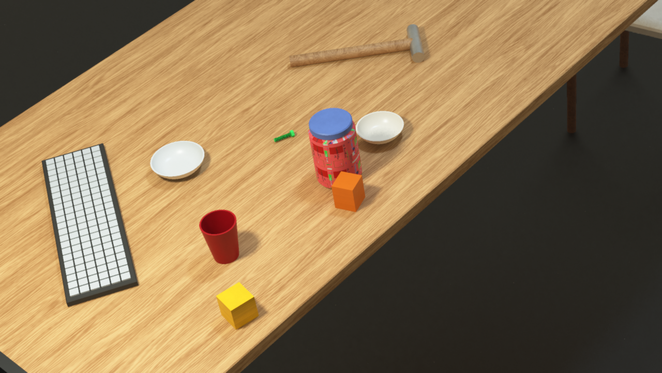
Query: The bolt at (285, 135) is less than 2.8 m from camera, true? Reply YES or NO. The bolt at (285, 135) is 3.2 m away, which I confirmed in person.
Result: NO
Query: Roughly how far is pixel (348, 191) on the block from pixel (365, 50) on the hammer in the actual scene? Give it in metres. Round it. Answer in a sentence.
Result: It comes to 0.7 m.
